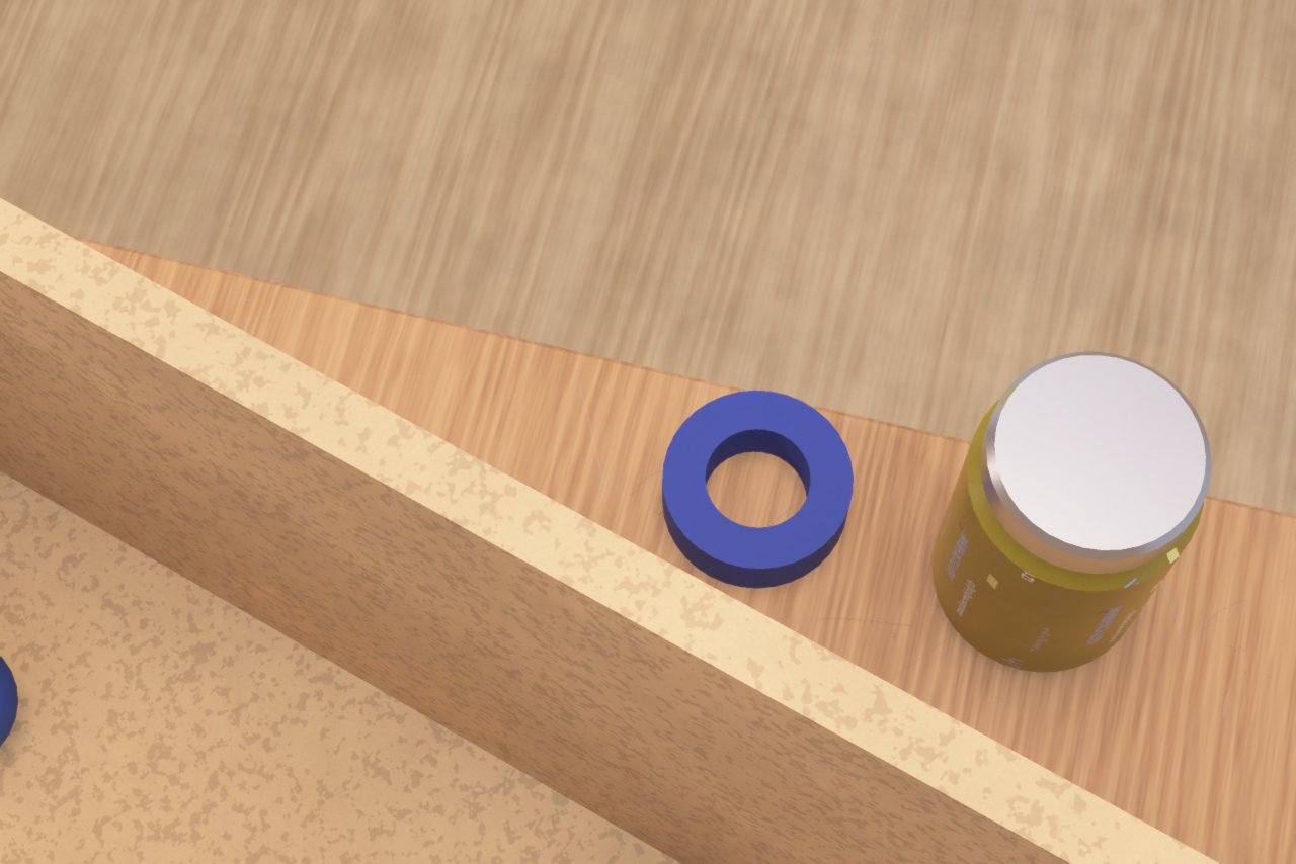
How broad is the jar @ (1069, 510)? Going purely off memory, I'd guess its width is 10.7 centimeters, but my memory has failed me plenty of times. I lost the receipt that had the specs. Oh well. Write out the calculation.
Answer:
Depth ≈ 56.7 cm
Opposite edges: (971, 443), (1163, 578)
Apparent size = √((1163 - 971)² + (578 - 443)²) = 235 px
Focal length ≈ 2120 px
Real size = depth · apparent size / focal length = 56.7 · 235 / 2120 = 6.3 cm
